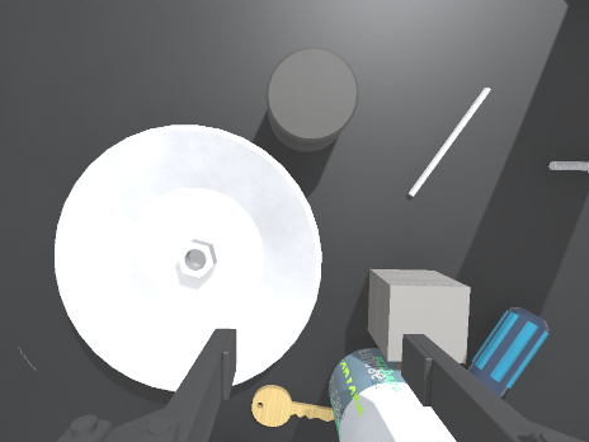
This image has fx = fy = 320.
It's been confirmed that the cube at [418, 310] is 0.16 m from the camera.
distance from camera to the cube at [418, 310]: 0.16 m.
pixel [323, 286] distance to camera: 0.196 m.
